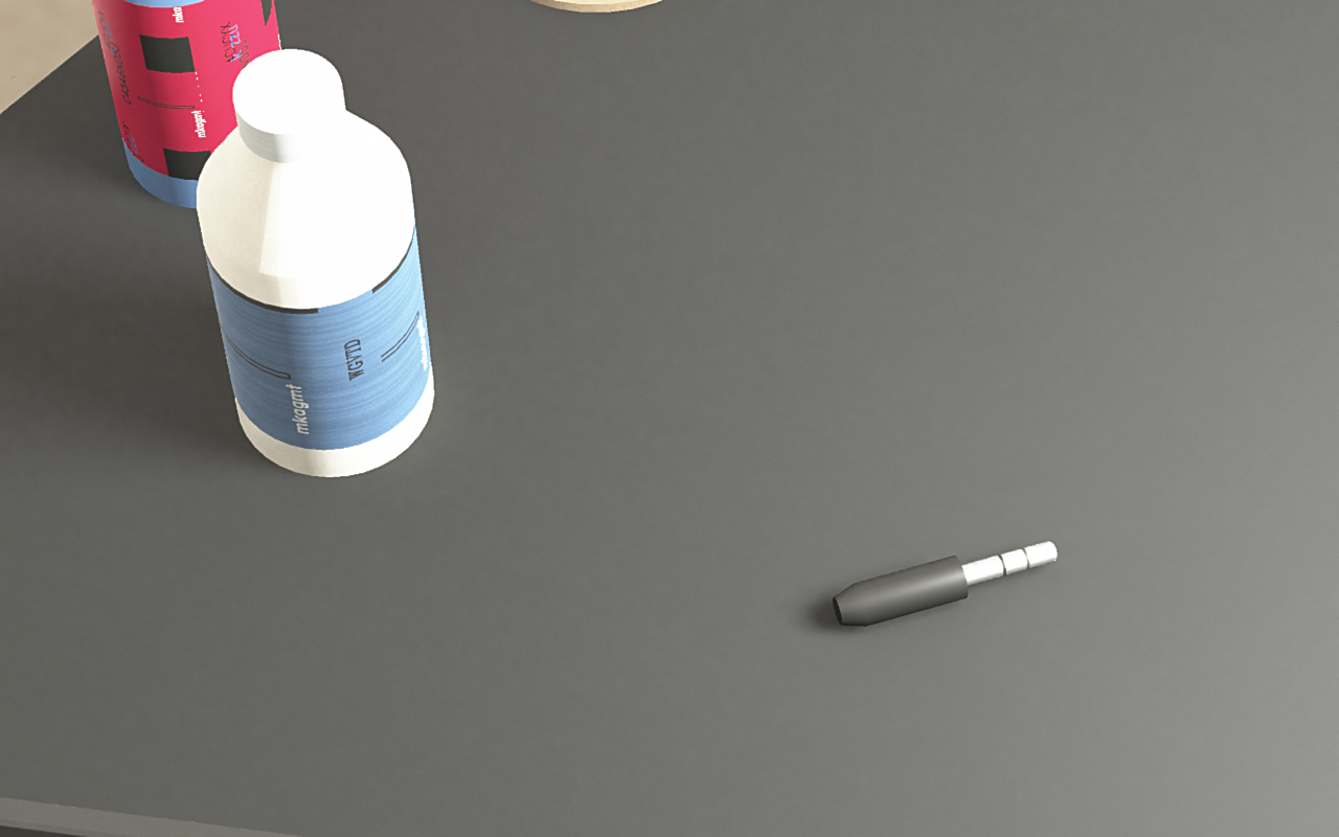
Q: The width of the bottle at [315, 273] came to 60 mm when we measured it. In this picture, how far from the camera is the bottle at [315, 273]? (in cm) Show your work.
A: Physical size ≈ 6.0 cm, as given
Endpoints: (212, 282), (416, 243)
Apparent size = sqrt((416 - 212)^2 + (282 - 243)^2) = 208 px
Focal length ≈ 3400 px
Depth = focal length * physical size / apparent size = 3400 * 6.0 / 208 = 98.1 cm
